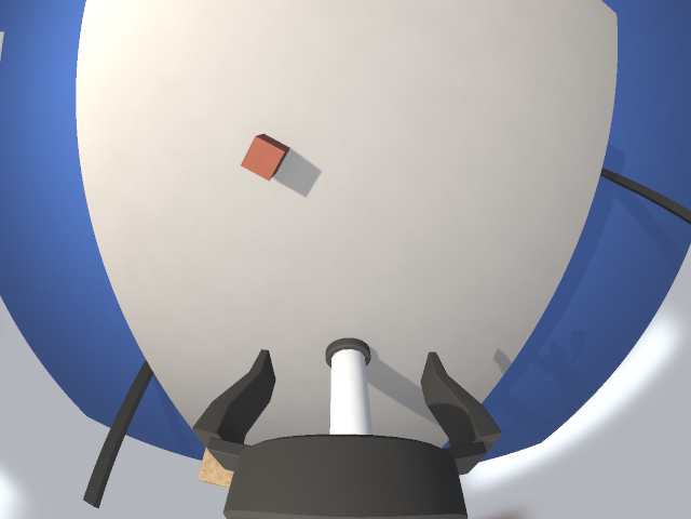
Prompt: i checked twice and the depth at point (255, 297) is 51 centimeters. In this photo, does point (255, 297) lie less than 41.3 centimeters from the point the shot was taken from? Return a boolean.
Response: False

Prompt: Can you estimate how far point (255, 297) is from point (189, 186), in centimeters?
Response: 24.5

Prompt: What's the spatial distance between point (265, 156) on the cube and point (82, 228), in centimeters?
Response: 202.4

